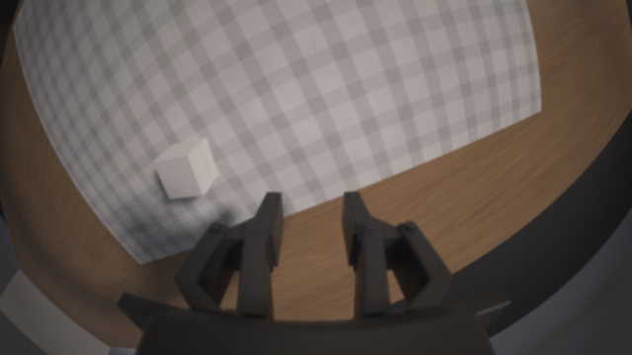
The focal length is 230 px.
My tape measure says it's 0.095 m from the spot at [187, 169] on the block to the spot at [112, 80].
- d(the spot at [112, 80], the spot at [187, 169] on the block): 0.095 m
